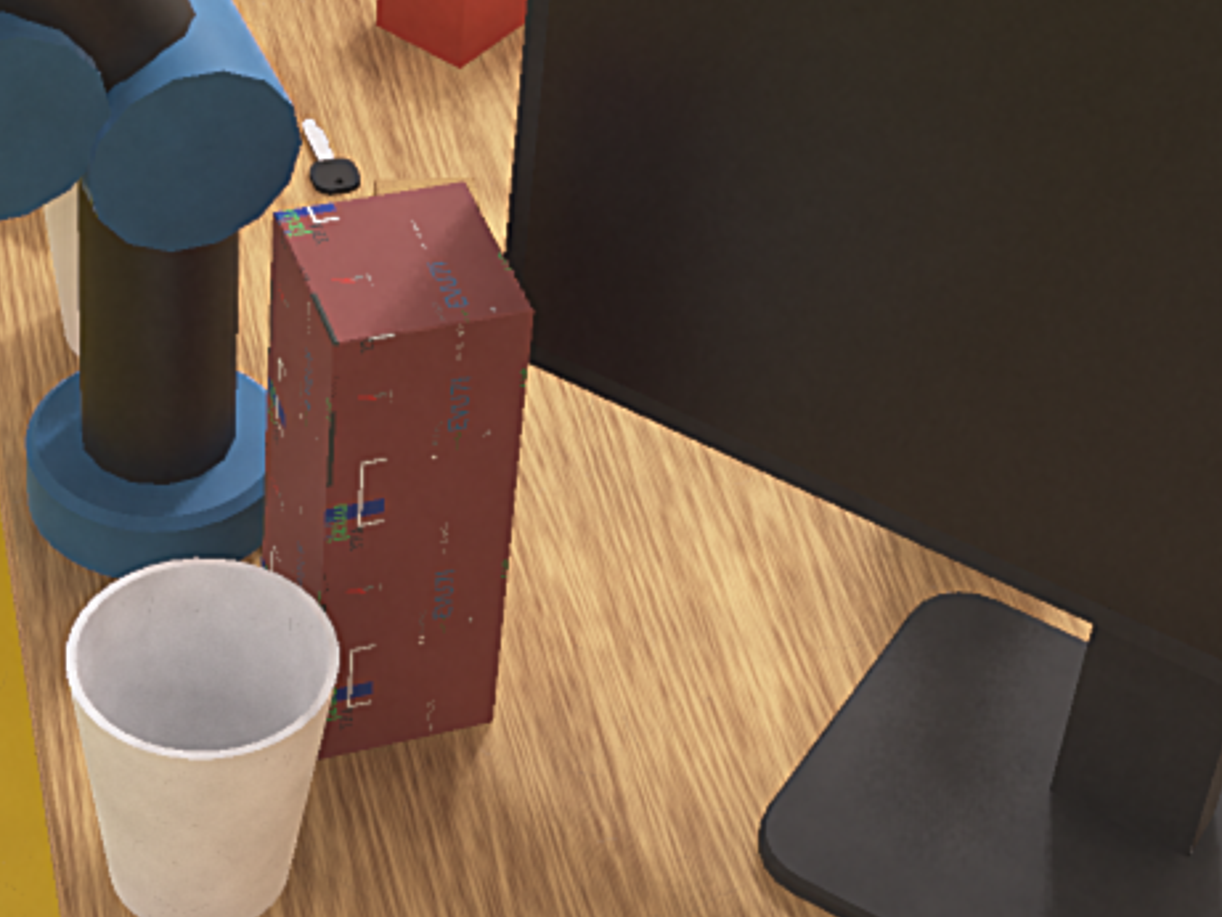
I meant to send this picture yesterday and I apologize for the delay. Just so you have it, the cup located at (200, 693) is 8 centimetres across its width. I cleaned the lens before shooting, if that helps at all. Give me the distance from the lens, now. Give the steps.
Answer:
Actual size: about 8.0 cm, as given
Edge pixels: (77, 715), (312, 772)
Size in the image = sqrt((312 - 77)^2 + (772 - 715)^2) = 242 px
Focal length: about 3240 px
Distance = focal length * actual size / size in the image = 3240 * 8.0 / 242 = 107.1 cm
